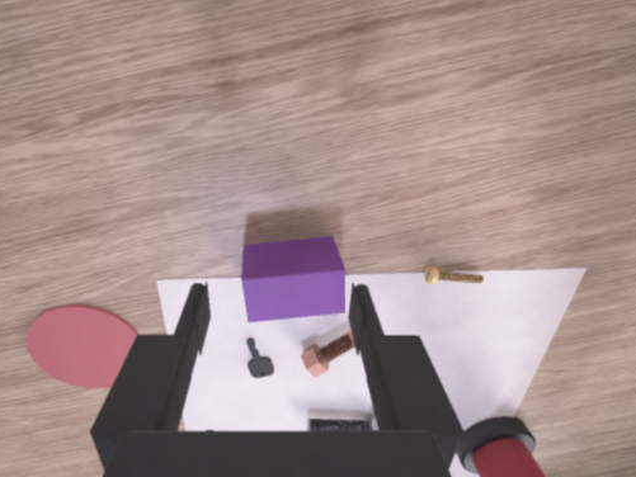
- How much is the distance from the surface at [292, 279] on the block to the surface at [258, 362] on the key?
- roughly 13.8 centimetres
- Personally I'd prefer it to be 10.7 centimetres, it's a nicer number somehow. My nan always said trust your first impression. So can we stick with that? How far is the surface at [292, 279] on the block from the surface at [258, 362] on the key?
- roughly 13.8 centimetres
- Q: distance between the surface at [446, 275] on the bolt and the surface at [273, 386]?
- roughly 20.2 centimetres
